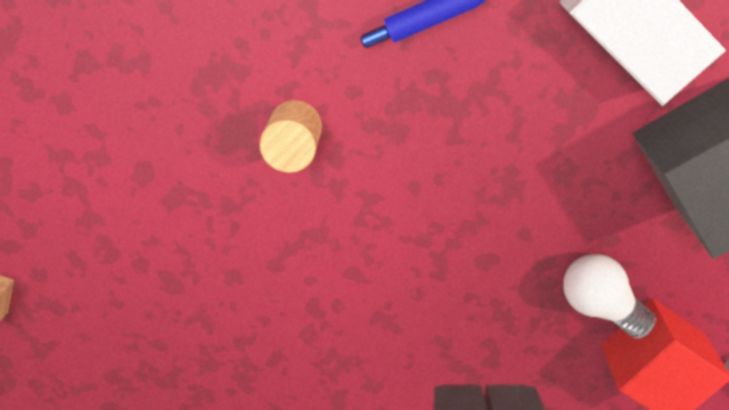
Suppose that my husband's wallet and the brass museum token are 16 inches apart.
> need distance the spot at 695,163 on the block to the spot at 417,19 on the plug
Somewhere around 4.3 inches.
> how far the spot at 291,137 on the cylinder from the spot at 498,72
They're about 3.3 inches apart.
